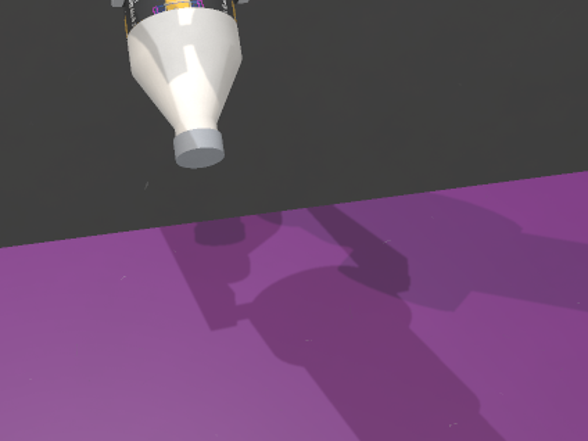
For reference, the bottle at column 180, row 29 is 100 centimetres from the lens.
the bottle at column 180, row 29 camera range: 100 centimetres
